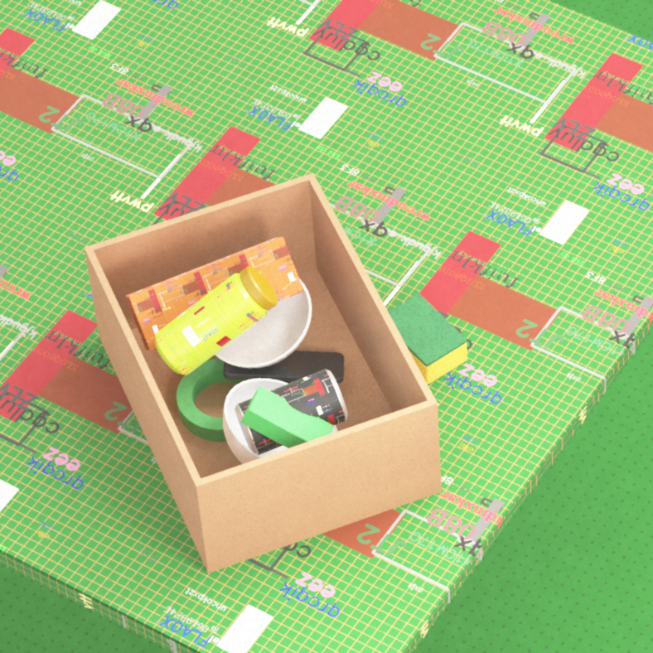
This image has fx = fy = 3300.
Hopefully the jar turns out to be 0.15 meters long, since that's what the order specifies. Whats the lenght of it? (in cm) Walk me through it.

Distance from the camera ~ 391.2 cm
Opposite edges: (164, 359), (267, 281)
Apparent size = sqrt((267 - 164)**2 + (359 - 281)**2) = 129 px
Physical size = distance from the camera * apparent size / focal length = 391.2 * 129 / 3300 = 15.3 cm
